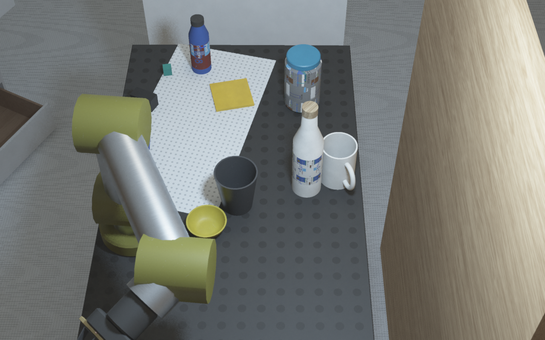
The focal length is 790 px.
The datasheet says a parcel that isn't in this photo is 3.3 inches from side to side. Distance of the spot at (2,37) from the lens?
~128.3 inches
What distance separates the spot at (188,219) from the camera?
~60.2 inches
